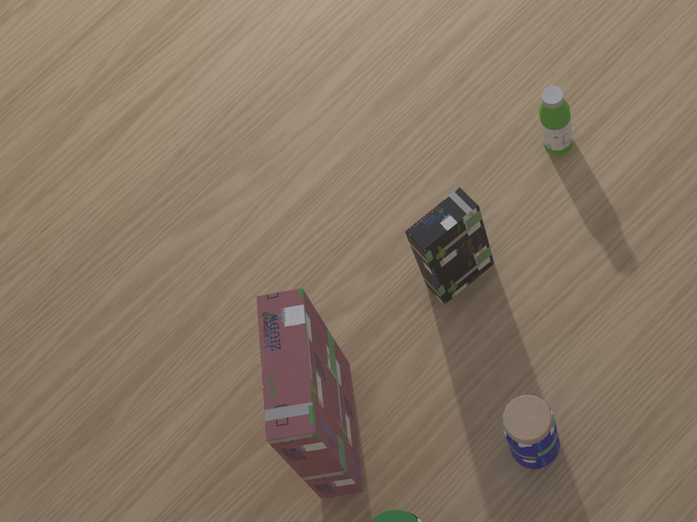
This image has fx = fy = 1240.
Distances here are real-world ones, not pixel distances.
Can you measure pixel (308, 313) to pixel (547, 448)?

0.35 meters

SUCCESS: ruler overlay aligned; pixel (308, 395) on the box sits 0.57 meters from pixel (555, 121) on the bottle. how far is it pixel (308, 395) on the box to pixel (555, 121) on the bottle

0.57 meters

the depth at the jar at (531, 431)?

1.54 meters

